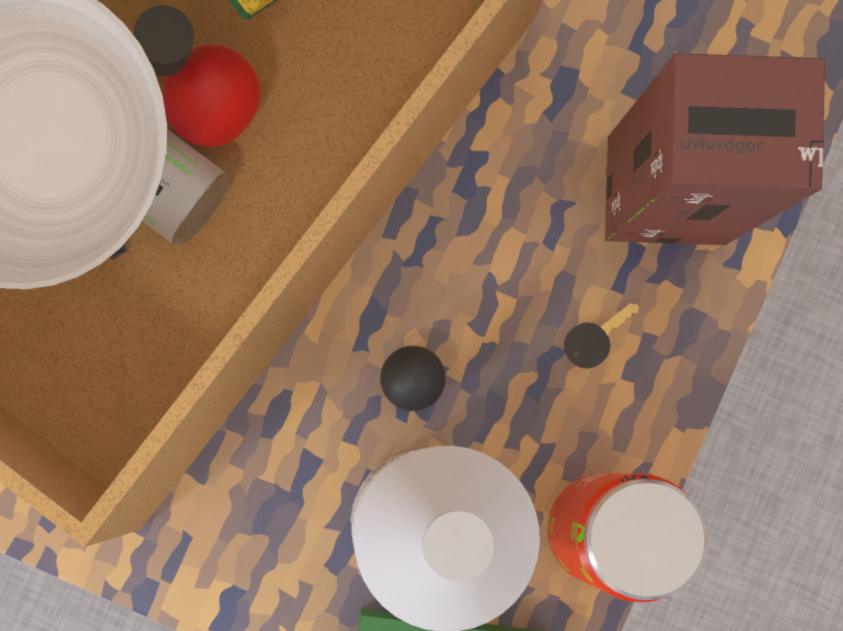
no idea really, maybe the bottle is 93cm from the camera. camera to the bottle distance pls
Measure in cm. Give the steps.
Real span ~ 8.6 cm
Edges: (356, 556), (537, 520)
Apparent span = sqrt((537 - 356)**2 + (556 - 520)**2) = 185 px
Focal length ~ 1640 px
Depth = focal length * real span / apparent span = 1640 * 8.6 / 185 = 76.2 cm
